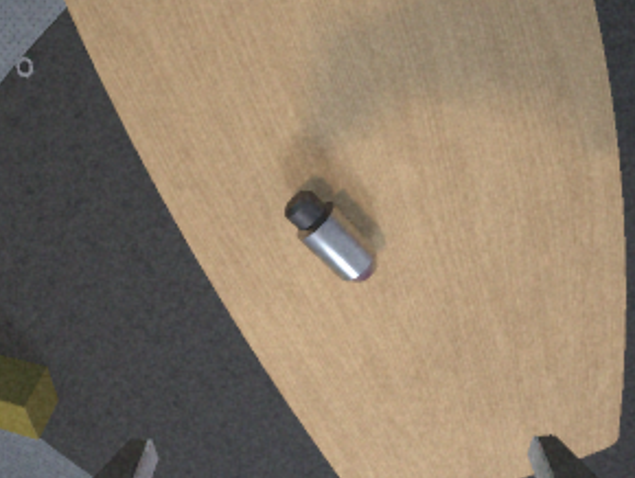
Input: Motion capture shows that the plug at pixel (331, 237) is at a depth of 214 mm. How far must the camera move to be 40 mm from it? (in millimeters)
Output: 174 mm
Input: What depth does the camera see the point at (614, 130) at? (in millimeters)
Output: 206 mm
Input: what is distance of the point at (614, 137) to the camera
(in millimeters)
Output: 208 mm
